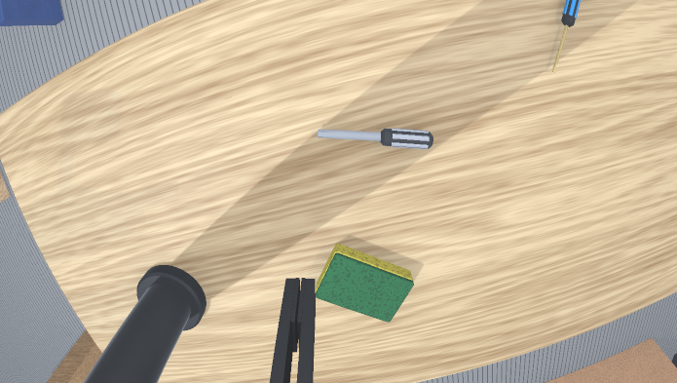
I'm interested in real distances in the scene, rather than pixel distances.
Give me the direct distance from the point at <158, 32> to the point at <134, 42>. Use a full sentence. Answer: Going straight from the point at <158, 32> to the point at <134, 42> covers 1.1in.
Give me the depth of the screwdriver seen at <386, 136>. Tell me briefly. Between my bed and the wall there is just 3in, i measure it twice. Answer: The depth of the screwdriver seen at <386, 136> is 13.4in.
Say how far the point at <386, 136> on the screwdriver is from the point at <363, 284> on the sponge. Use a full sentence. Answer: Between the point at <386, 136> on the screwdriver and the point at <363, 284> on the sponge, the distance is 6.1in.
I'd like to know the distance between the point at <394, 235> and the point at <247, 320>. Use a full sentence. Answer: The direct distance between the point at <394, 235> and the point at <247, 320> works out to 8.3in.
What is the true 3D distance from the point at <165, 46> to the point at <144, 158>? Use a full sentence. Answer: The vector from the point at <165, 46> to the point at <144, 158> has a length of 4.8in.
